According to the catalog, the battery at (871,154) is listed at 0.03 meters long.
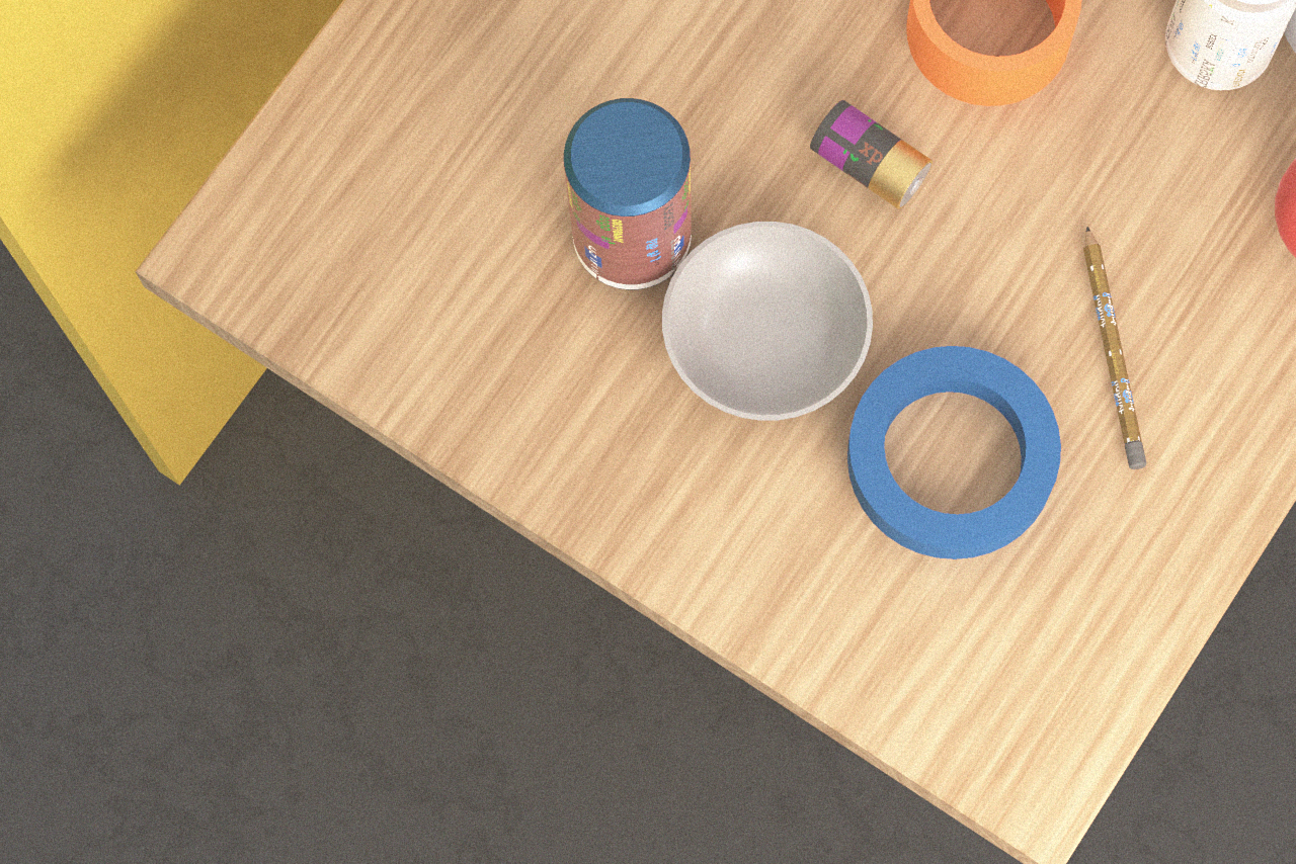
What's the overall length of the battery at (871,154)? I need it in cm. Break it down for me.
True span ≈ 3.0 cm (from the question)
So the length is 3.0 cm.
